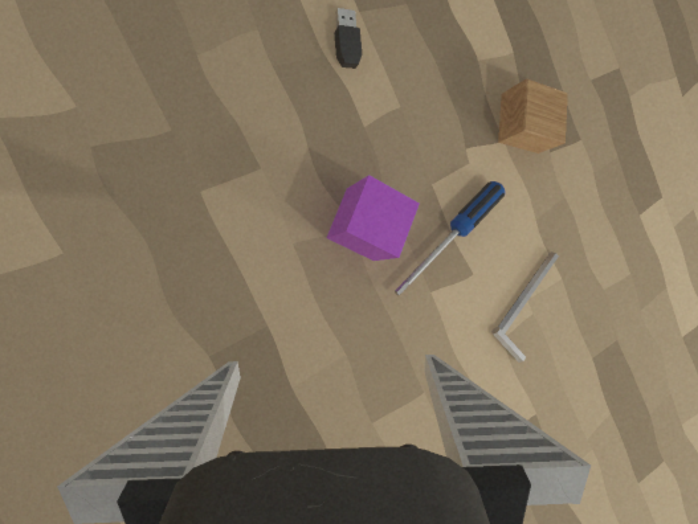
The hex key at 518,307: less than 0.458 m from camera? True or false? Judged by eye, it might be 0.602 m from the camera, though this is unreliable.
True

